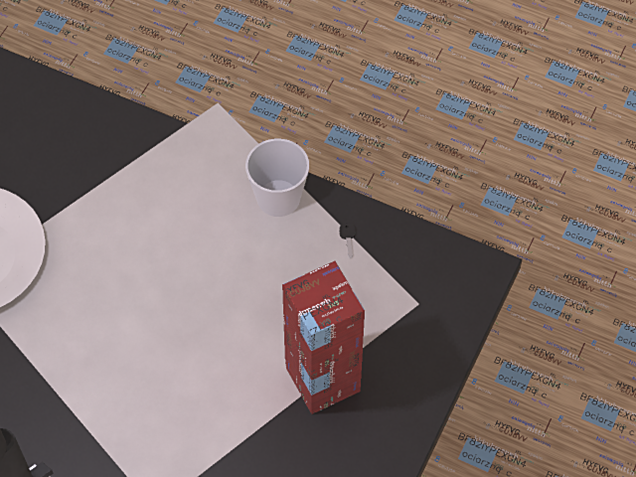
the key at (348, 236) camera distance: 2.1 m.
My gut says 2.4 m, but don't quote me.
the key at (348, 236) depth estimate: 2.1 m.
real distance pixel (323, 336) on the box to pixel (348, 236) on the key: 0.3 m.
